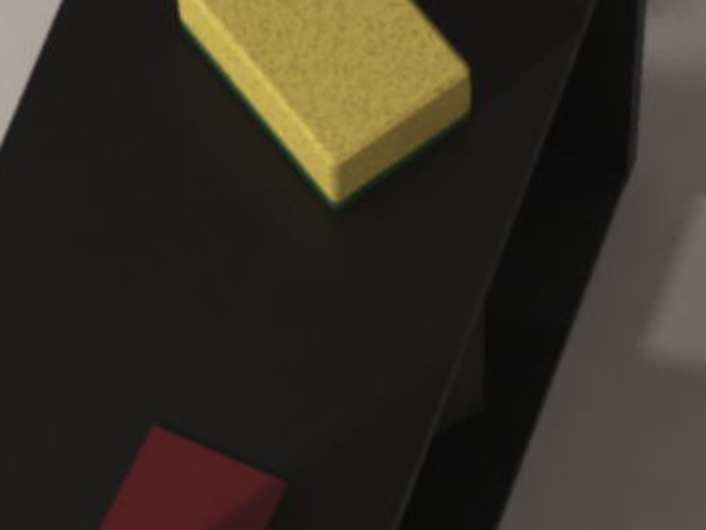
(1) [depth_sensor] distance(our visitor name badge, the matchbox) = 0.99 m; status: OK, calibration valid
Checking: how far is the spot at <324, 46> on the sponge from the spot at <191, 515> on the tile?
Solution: I'd say 0.16 m.
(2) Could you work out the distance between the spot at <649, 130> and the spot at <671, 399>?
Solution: Roughly 0.12 m in a straight line.
